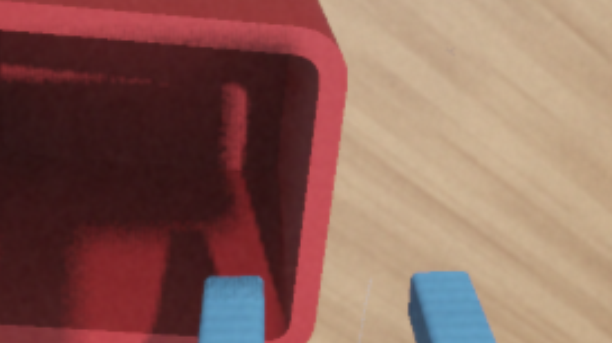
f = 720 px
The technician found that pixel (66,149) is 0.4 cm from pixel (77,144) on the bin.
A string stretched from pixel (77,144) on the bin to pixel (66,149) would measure 0.4 cm.
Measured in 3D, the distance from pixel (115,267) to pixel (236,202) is 4.8 cm.
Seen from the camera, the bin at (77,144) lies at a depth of 22.6 cm.
